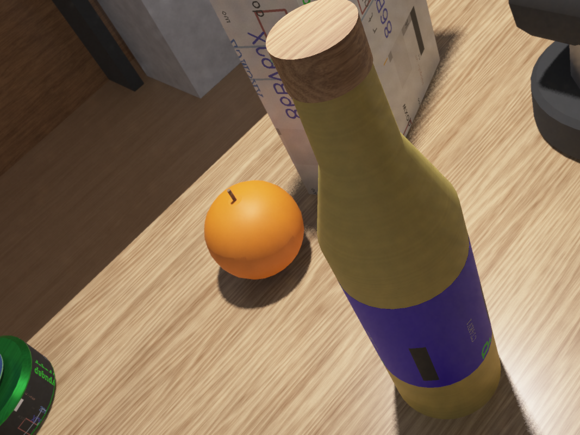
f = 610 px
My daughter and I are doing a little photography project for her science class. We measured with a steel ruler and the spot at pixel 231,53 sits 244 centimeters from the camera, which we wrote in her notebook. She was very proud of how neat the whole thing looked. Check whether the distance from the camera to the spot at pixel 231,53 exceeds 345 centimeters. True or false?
False
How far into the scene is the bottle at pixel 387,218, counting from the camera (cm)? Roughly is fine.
The camera sees the bottle at pixel 387,218 at a depth of 22 centimeters.
